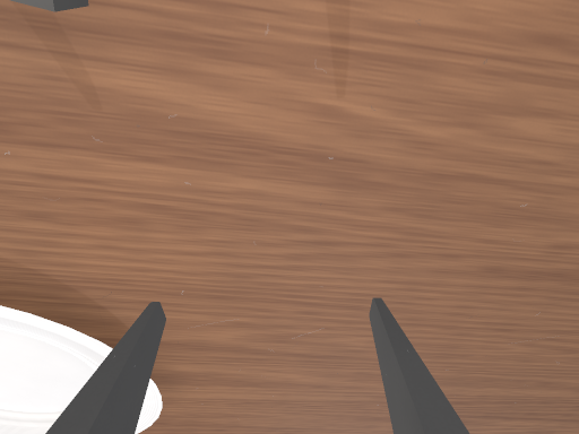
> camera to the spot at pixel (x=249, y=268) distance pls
18.6 cm
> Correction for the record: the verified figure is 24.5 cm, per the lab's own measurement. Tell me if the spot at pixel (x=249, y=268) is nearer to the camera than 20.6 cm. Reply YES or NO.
NO
